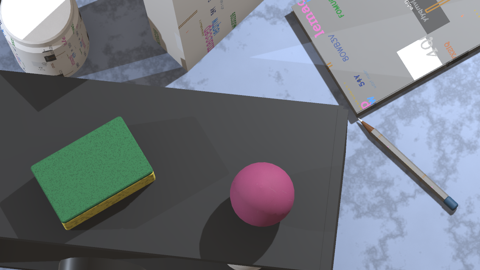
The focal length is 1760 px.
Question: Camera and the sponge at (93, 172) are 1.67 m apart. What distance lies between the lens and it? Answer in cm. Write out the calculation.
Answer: Depth ≈ 167.0 cm, as given
There's nothing to calculate: the depth is 167.0 cm.
